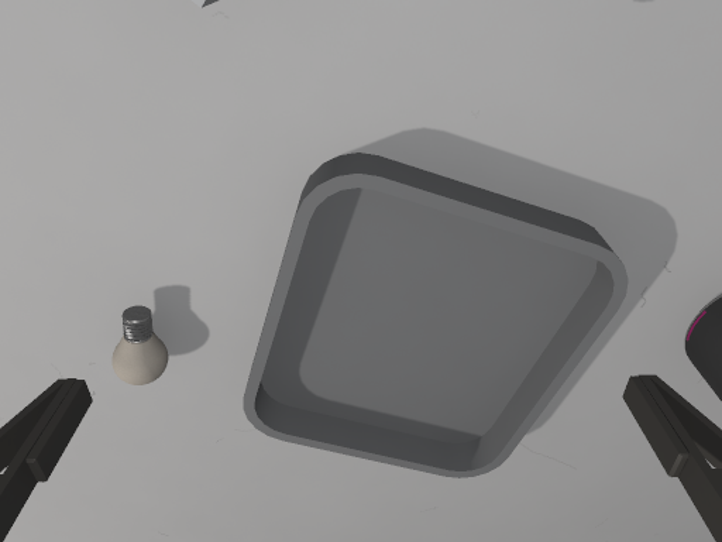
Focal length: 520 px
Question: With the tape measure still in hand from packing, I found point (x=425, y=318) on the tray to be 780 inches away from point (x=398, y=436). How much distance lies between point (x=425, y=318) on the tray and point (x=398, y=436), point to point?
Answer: It looks closer to 3 inches, so I'd double-check that 780 inches.

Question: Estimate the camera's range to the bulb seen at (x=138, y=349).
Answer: 8.8 inches.

